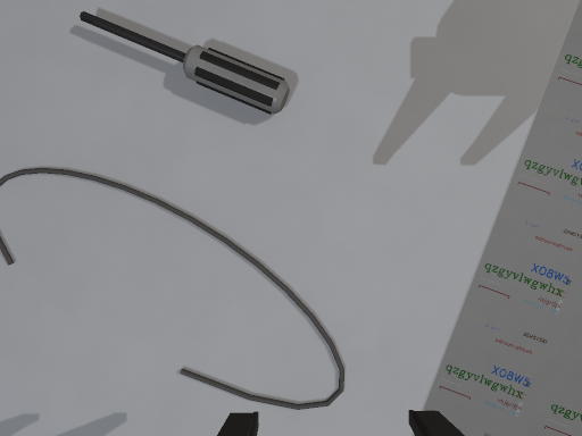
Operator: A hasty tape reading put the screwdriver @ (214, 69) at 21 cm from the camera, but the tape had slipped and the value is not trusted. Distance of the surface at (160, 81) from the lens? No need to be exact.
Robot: That's 28 cm.
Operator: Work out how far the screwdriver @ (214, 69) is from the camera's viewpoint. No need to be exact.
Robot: Depth: 26 cm.
